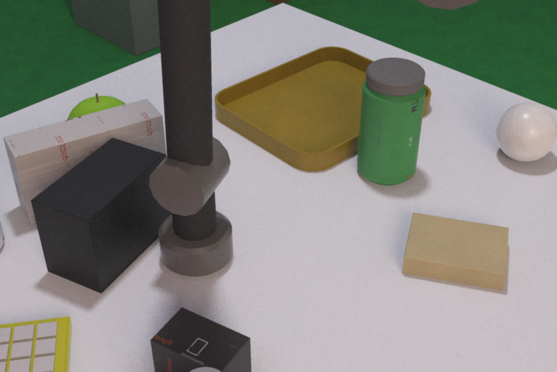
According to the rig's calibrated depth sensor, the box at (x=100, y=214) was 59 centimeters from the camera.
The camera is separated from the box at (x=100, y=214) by 59 centimeters.
